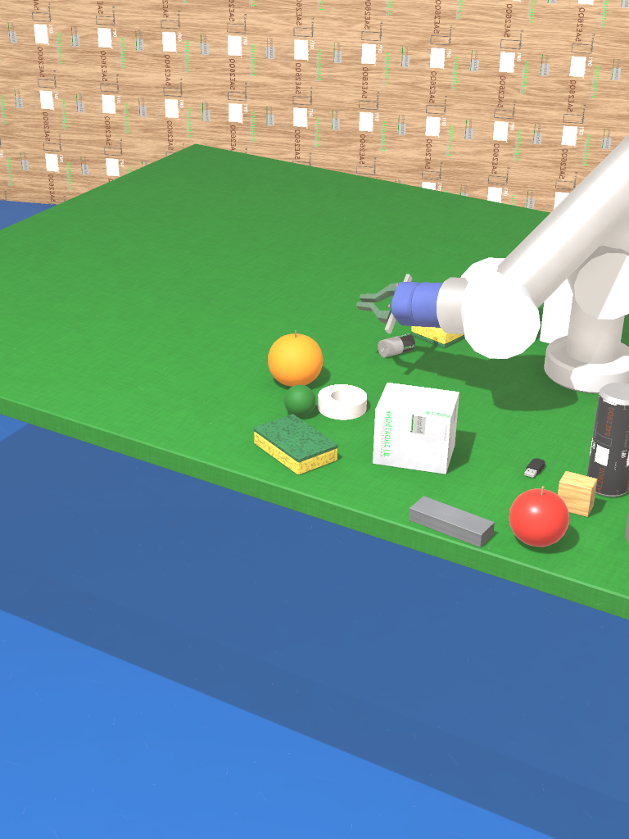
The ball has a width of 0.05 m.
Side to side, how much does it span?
0.05 m
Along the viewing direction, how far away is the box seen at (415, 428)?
approximately 1.92 m
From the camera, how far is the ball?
approximately 2.06 m
